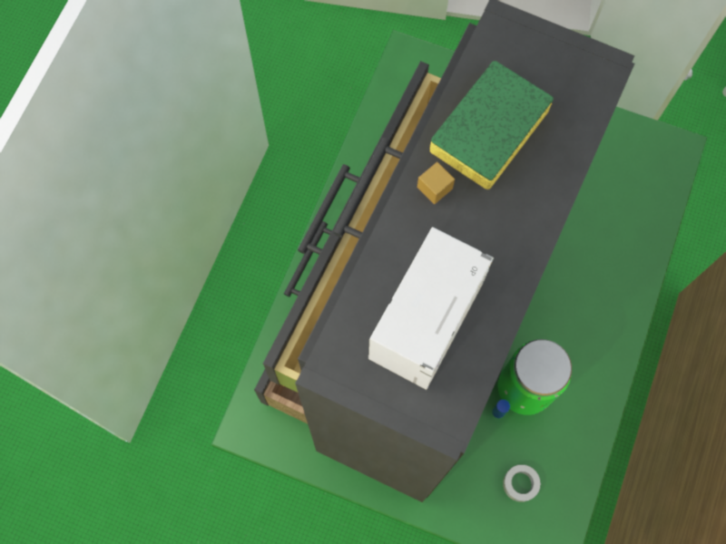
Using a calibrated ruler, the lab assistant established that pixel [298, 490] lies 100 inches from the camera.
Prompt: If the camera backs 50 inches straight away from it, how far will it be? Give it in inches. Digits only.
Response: 150

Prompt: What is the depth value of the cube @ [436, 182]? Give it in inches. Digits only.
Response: 46.5

